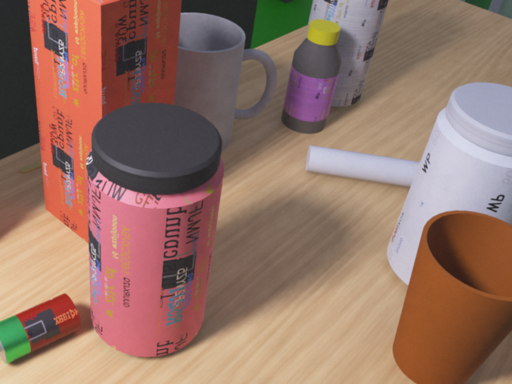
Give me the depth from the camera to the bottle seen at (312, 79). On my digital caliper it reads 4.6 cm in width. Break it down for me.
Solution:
Physical size = 4.6 cm, as given
Edges: (290, 70), (336, 82)
Apparent size = √((336 - 290)² + (82 - 70)²) = 48 px
Focal length ≈ 620 px
Distance = focal length · physical size / apparent size = 620 · 4.6 / 48 = 59.4 cm
